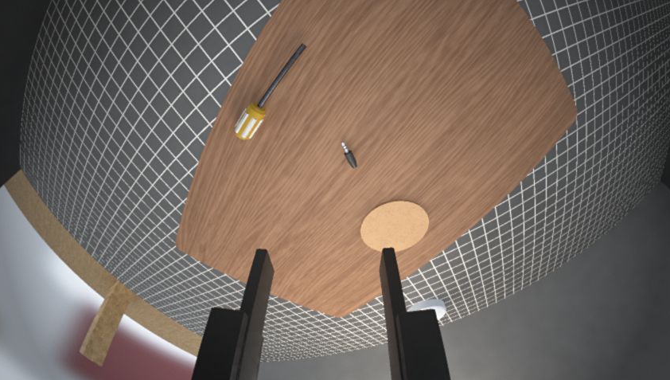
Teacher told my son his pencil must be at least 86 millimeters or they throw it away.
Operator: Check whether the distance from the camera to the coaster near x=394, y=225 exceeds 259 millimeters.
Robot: yes
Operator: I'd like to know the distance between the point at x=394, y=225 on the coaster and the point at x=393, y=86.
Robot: 188 millimeters
